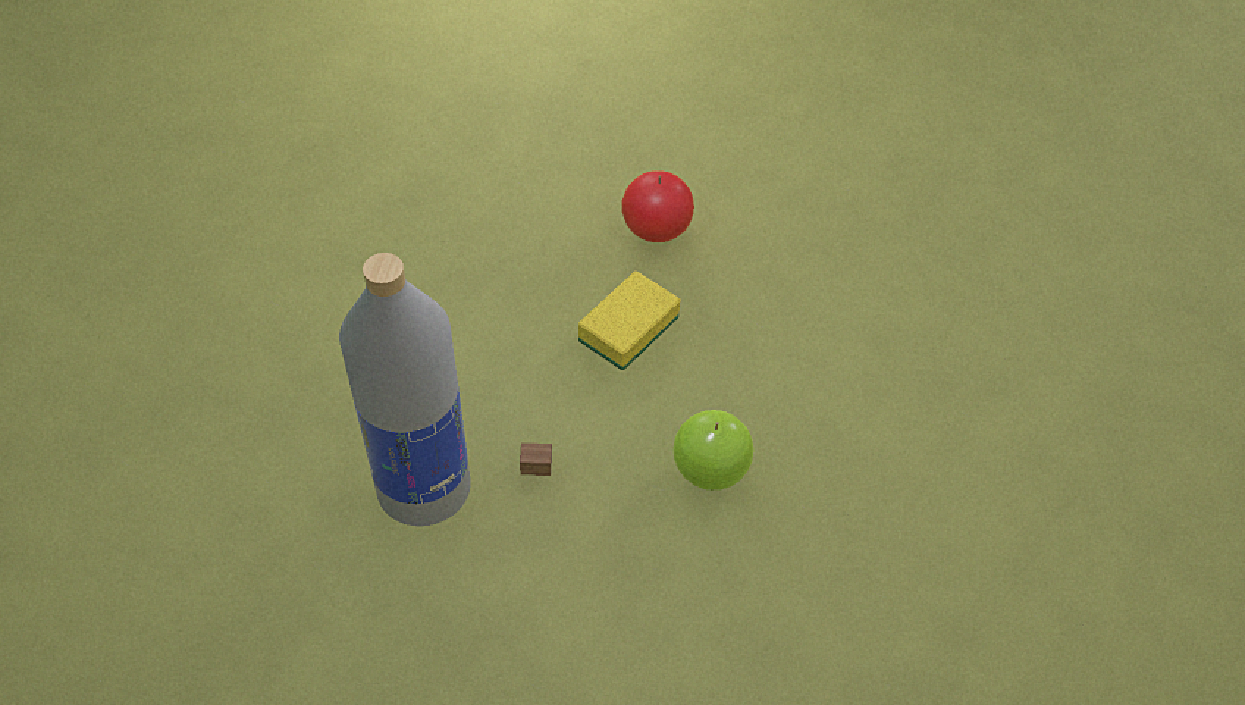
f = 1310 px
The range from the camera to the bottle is 104.1 cm.
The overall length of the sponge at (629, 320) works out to 9.7 cm.
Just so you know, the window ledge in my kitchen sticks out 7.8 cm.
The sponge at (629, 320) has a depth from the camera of 131.6 cm.
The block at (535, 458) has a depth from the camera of 122.4 cm.
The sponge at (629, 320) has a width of 6.6 cm.
